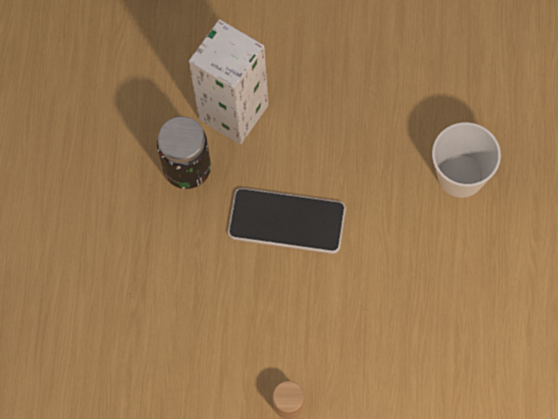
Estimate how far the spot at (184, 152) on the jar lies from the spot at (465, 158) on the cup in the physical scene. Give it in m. Approx. 0.39 m.
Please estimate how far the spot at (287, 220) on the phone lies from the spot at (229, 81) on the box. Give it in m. Approx. 0.24 m.
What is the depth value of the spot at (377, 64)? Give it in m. Approx. 2.24 m.
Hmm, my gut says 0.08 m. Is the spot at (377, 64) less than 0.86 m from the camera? No.
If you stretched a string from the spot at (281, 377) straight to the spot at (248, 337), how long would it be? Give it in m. Approx. 0.07 m.
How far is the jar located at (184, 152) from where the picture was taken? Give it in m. Approx. 2.08 m.
